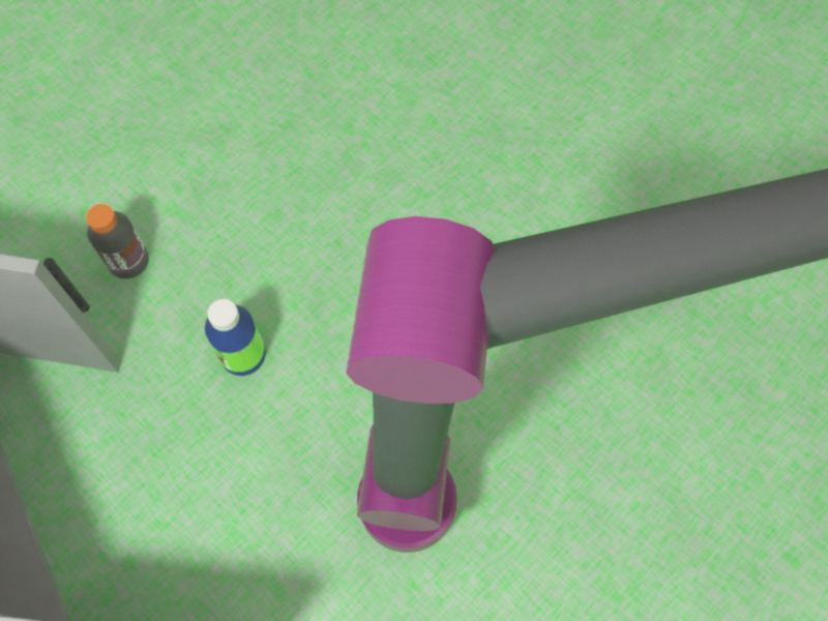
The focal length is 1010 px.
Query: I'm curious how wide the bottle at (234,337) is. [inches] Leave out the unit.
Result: 2
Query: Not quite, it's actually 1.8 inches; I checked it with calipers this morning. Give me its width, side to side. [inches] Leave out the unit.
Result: 1.8
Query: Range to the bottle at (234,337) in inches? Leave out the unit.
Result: 37.6
